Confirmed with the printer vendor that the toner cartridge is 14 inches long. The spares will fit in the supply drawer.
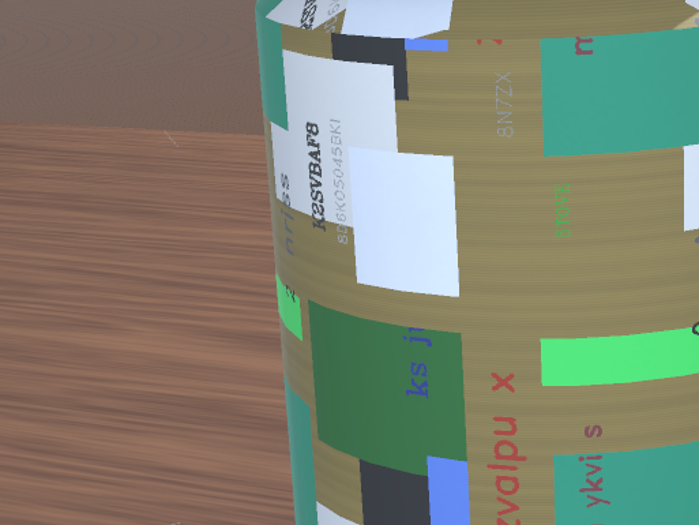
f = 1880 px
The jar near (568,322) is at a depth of 9 inches.
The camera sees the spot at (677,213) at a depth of 8.9 inches.
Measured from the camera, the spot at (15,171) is 27.8 inches away.
